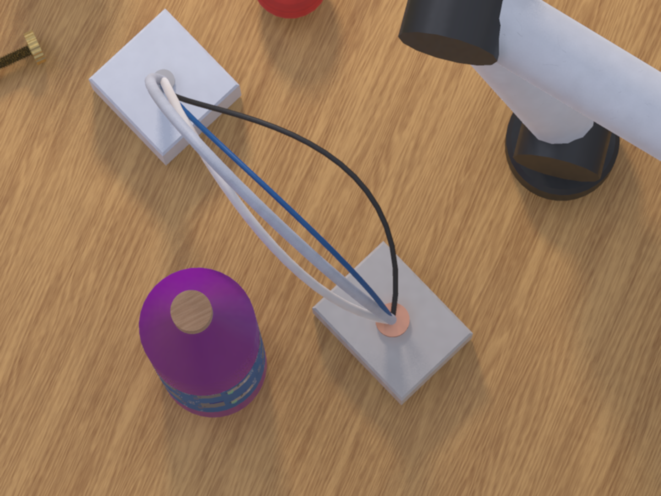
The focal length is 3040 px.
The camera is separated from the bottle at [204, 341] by 7.3 feet.
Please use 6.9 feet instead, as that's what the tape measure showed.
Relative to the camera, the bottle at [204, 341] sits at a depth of 6.9 feet.
